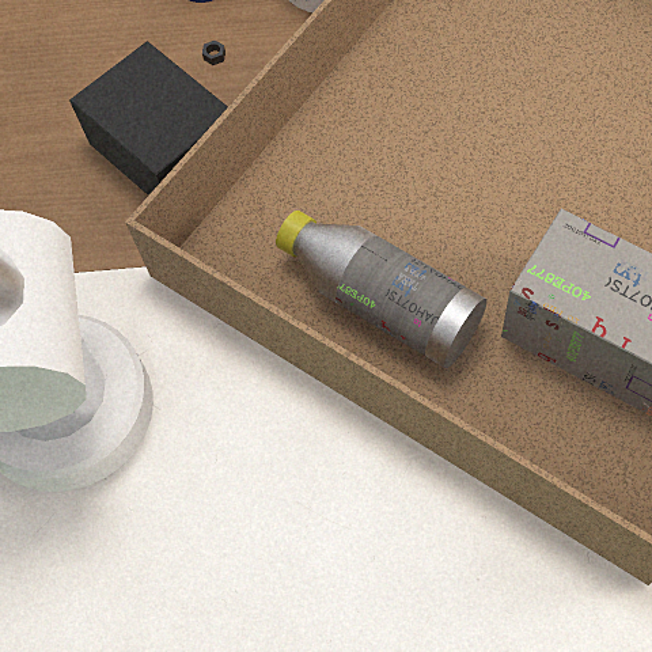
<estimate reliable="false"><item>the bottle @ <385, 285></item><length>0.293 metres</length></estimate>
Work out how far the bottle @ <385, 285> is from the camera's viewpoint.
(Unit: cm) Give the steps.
Physical size ~ 15.0 cm
Edge pixels: (281, 225), (471, 336)
Apparent size = sqrt((471 - 281)**2 + (336 - 225)**2) = 220 px
Focal length ~ 1070 px
Depth = focal length * physical size / apparent size = 1070 * 15.0 / 220 = 73.0 cm
